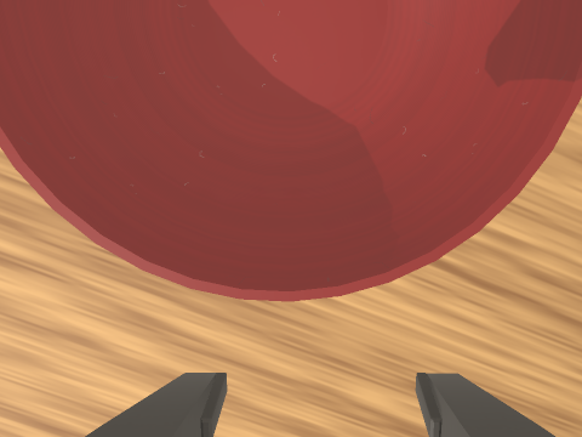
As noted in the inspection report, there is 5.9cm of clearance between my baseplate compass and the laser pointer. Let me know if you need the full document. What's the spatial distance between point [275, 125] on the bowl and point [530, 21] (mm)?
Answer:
83
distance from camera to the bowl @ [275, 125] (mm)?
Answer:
181
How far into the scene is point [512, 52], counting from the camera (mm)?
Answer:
146
